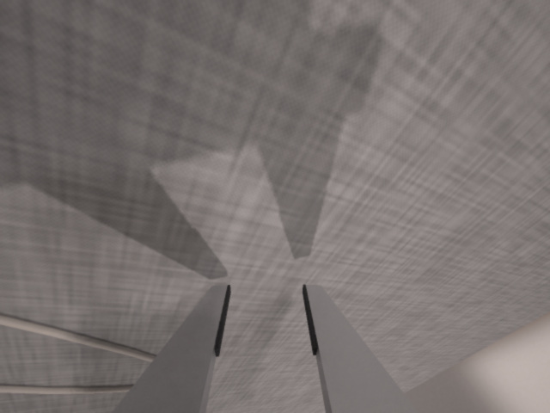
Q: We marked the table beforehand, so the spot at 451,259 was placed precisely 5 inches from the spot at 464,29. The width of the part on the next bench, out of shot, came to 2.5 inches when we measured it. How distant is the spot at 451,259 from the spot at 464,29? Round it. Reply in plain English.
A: Using the given value, 5 inches.
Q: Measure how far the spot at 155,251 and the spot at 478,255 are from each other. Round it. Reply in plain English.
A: 7 inches
